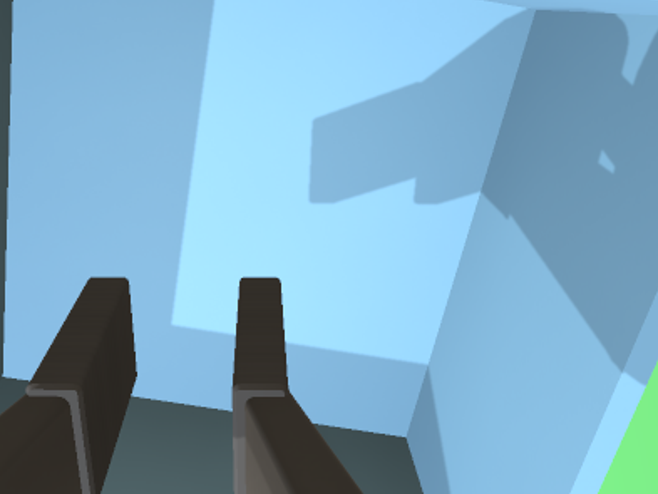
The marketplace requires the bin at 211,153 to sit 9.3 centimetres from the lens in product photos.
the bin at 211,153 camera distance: 14.6 centimetres
